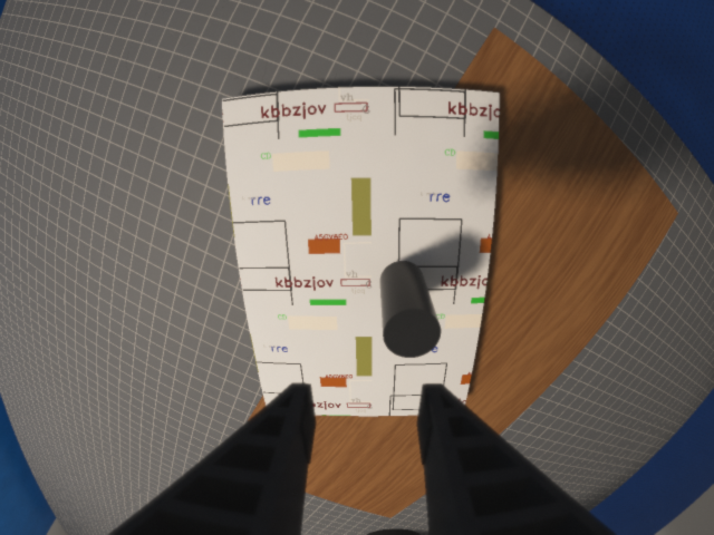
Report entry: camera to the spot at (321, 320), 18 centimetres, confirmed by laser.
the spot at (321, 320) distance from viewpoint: 18 centimetres.
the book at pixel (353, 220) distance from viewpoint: 16 centimetres.
